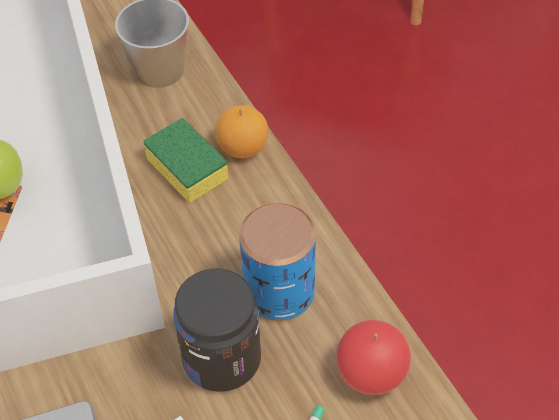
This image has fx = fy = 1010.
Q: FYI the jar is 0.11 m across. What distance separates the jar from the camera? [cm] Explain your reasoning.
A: Actual span ≈ 11.0 cm (from the question)
Edges: (178, 338), (259, 321)
Apparent span = sqrt((259 - 178)^2 + (338 - 321)^2) = 83 px
Distance from the camera = focal length * actual span / apparent span = 1010 * 11.0 / 83 = 133.9 cm
